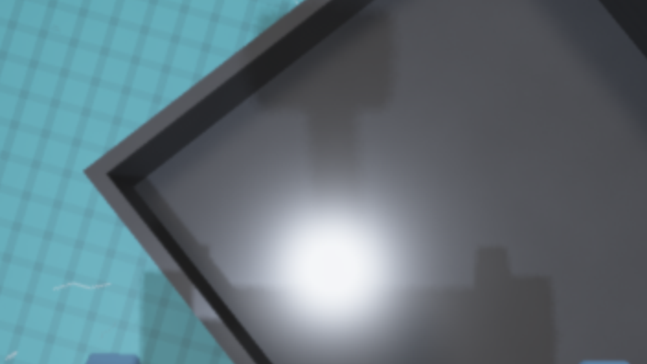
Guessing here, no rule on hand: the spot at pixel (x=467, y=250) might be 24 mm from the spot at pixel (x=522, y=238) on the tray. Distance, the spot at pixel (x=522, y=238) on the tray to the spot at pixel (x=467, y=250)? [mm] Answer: 19 mm
